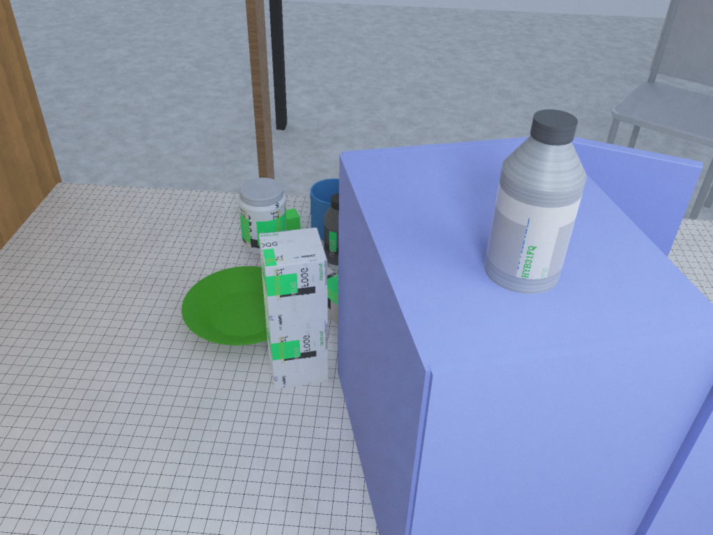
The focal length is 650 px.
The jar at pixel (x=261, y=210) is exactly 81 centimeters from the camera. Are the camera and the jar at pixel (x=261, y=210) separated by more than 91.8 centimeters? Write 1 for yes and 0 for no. 0
